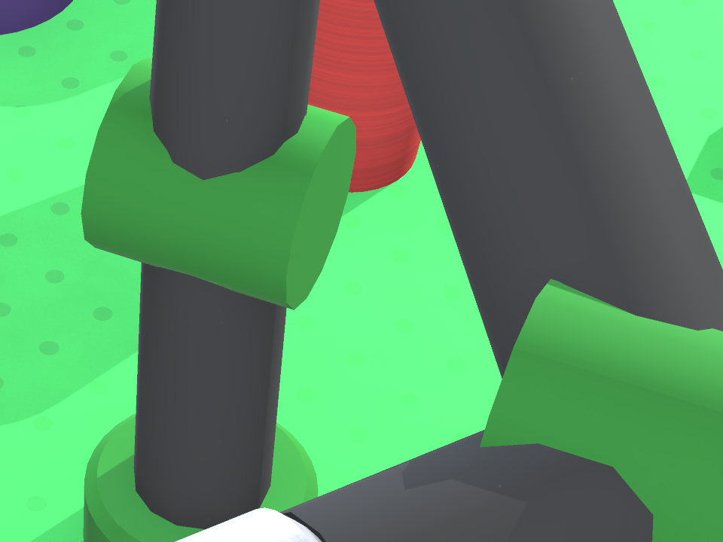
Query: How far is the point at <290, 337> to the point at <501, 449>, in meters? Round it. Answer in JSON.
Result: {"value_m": 0.52}
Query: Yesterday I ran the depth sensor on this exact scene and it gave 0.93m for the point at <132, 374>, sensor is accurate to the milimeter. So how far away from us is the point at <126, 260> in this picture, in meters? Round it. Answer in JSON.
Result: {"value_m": 0.97}
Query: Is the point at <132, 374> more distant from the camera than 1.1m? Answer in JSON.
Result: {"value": false}
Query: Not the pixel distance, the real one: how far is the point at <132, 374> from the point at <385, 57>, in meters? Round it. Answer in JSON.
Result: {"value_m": 0.14}
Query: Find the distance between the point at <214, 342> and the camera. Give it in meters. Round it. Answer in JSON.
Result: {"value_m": 0.78}
